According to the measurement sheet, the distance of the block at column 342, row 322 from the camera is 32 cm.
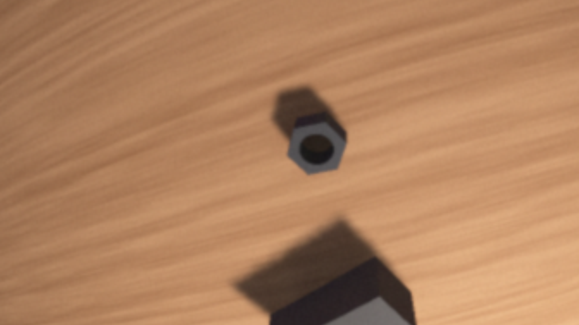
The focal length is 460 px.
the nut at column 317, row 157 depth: 29.7 cm
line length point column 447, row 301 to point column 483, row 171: 13.1 cm
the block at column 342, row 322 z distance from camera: 32 cm
